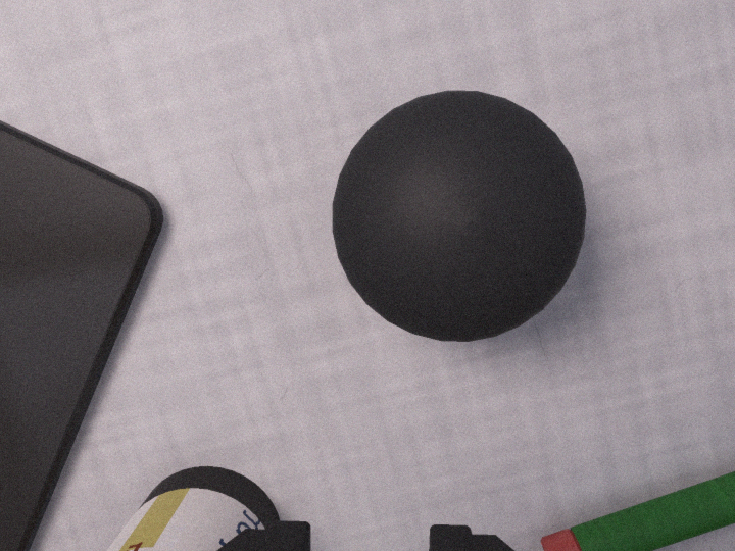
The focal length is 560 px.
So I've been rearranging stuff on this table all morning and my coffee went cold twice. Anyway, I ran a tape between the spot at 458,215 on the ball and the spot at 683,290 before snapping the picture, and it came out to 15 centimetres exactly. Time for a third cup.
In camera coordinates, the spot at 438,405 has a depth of 27 centimetres.
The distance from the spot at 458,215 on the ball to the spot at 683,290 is 15 centimetres.
